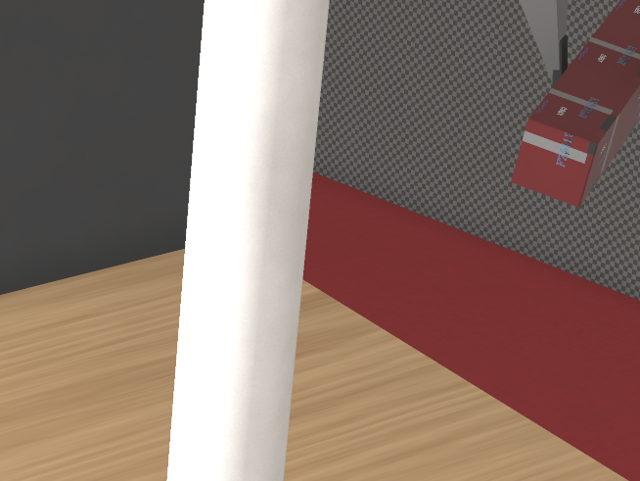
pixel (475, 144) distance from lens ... 401 cm
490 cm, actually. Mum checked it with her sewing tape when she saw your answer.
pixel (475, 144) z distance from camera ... 490 cm
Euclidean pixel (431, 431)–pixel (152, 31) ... 44 cm
